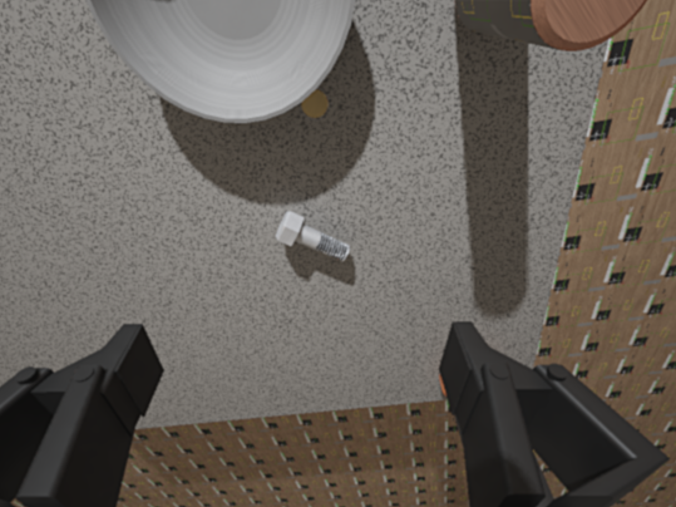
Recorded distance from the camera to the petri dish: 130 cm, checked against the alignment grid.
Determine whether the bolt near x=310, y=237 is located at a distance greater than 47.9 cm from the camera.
no

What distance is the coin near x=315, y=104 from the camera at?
about 30.9 cm

